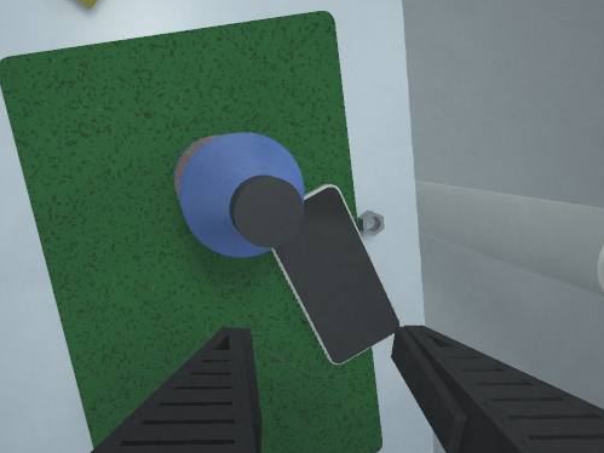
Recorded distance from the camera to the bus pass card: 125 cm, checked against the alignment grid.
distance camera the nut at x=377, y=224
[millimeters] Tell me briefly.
The nut at x=377, y=224 is at a depth of 405 mm.

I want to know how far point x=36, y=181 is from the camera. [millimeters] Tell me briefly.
The distance from the camera to point x=36, y=181 is 309 mm.

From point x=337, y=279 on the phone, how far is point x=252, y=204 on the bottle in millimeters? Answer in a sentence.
The vector from point x=337, y=279 on the phone to point x=252, y=204 on the bottle has a length of 233 mm.

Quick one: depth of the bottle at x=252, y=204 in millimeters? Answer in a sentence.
The camera is separated from the bottle at x=252, y=204 by 178 mm.

